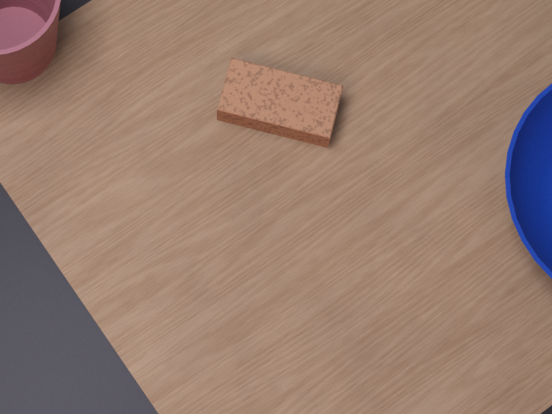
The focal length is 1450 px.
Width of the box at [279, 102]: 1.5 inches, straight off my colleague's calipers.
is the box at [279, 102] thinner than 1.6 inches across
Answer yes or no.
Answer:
yes
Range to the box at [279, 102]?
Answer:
33.7 inches
